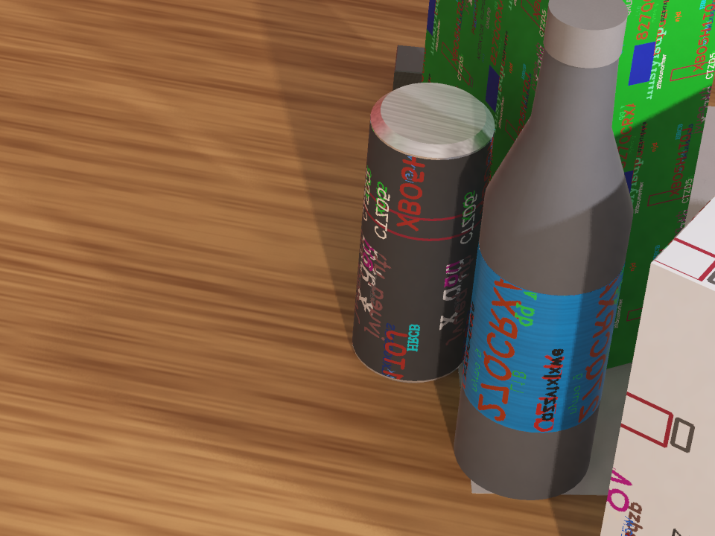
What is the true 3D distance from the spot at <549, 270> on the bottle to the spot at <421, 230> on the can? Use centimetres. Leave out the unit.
8.9
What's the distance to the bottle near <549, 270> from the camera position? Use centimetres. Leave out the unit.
90
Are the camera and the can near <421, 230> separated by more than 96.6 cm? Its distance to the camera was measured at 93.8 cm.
No.
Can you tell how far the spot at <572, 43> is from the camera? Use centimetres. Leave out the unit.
82.1
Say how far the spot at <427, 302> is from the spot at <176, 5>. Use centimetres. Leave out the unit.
32.3
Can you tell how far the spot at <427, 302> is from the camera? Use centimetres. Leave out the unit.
96.3
